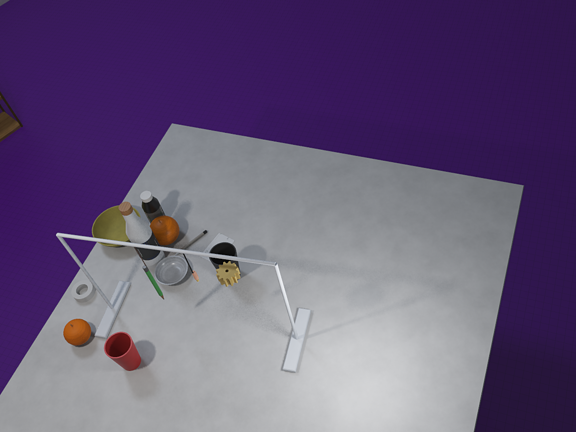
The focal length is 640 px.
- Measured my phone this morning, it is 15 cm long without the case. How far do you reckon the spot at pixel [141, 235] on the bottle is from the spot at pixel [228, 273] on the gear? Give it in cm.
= 41
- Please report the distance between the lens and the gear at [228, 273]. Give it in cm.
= 126
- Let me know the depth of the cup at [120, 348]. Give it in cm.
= 151
